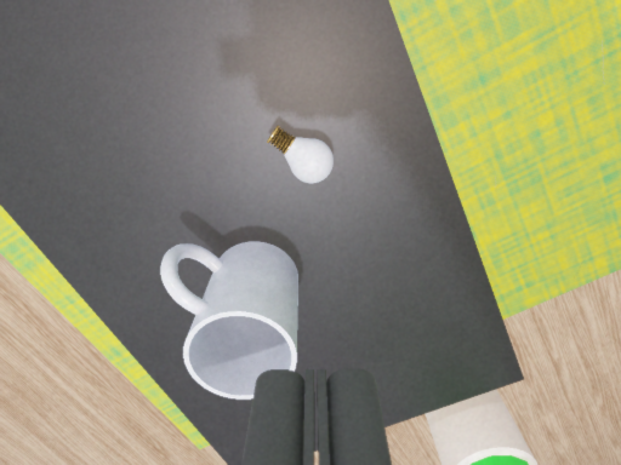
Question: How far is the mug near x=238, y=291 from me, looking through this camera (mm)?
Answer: 251 millimetres.

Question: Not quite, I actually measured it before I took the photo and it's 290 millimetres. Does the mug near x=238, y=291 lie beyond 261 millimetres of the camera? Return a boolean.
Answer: True

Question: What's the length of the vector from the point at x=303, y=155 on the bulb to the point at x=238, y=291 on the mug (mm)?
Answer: It comes to 109 millimetres.

